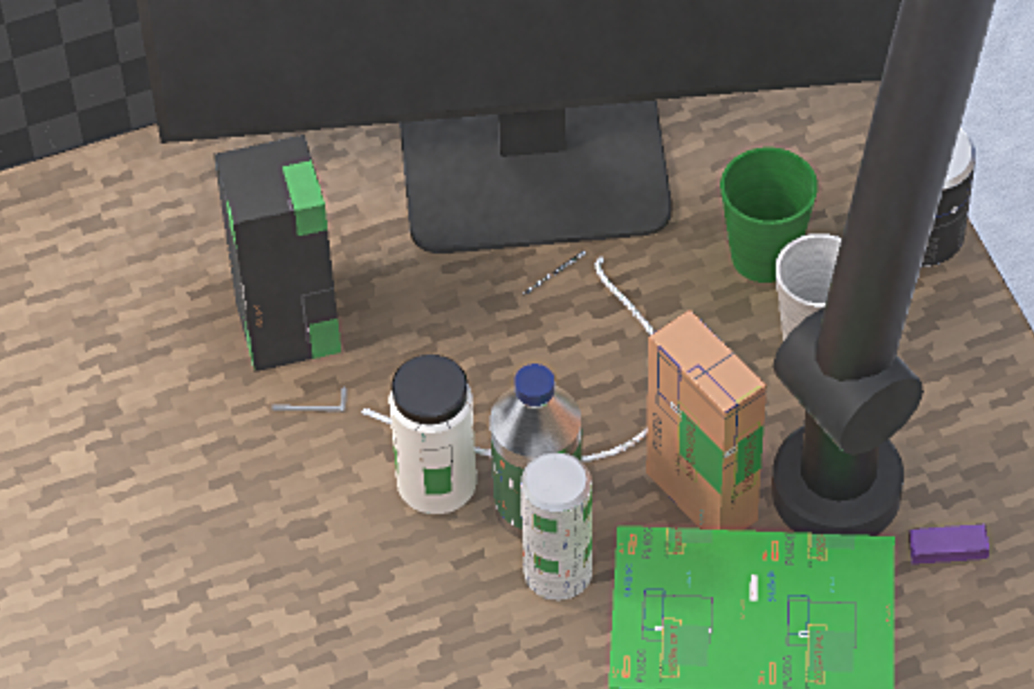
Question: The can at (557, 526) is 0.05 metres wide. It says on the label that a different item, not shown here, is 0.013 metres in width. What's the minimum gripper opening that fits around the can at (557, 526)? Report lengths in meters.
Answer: 0.05 metres

